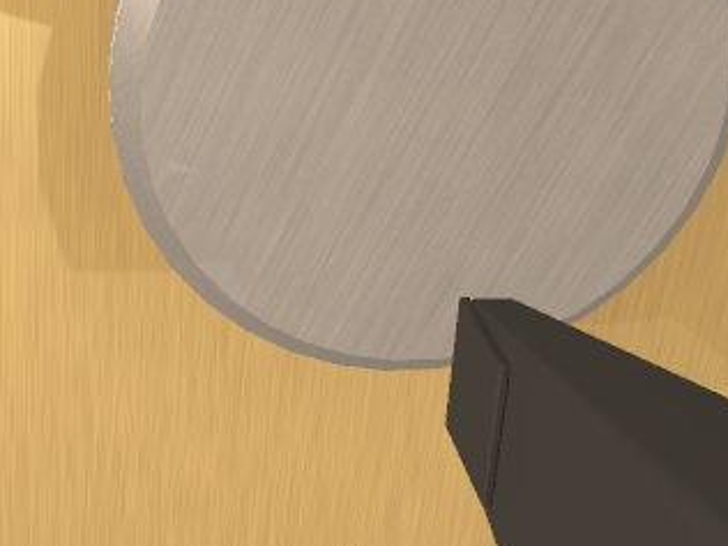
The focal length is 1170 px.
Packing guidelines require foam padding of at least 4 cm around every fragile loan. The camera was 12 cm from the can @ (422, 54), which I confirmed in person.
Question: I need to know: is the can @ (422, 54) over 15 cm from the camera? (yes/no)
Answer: No.

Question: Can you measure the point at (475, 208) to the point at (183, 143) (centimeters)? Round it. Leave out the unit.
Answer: 3

